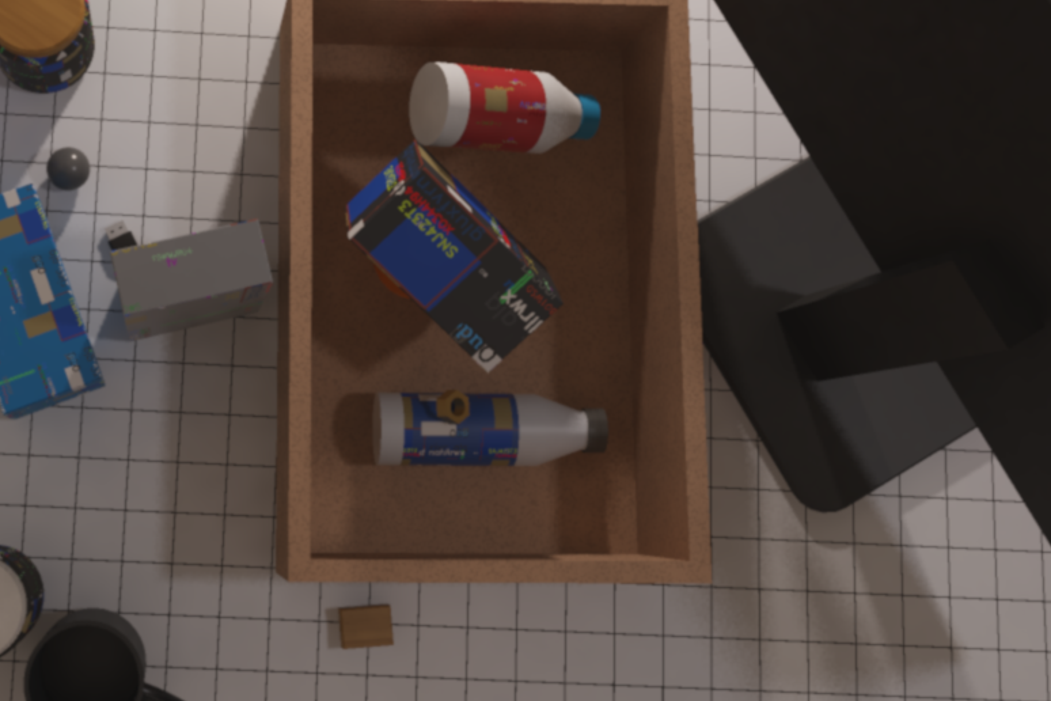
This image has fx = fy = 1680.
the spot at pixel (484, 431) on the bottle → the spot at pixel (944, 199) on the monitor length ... 0.328m.
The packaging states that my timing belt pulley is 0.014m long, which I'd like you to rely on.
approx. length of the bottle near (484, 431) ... 0.159m.
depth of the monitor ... 0.943m.
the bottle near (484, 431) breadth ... 0.047m.
